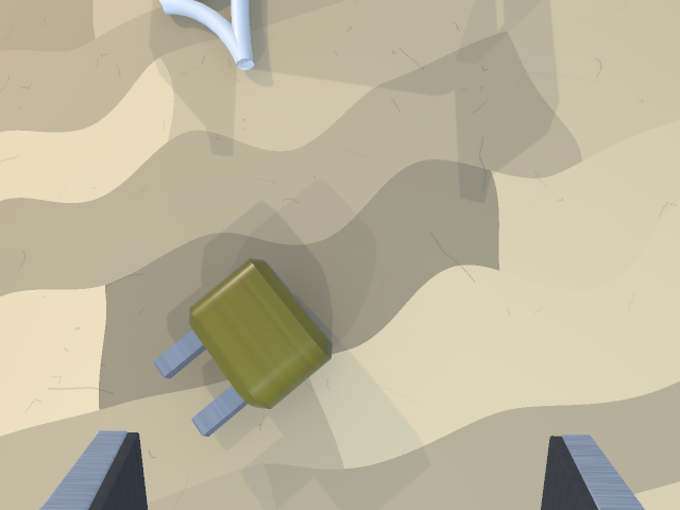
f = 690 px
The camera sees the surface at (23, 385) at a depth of 22.8cm.
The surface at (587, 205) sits 20.9cm from the camera.
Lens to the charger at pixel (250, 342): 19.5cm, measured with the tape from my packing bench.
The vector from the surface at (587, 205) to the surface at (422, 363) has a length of 7cm.
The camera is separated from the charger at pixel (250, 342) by 19.5cm.
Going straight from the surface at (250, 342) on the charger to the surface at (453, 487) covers 7cm.
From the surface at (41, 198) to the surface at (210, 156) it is 6.6cm.
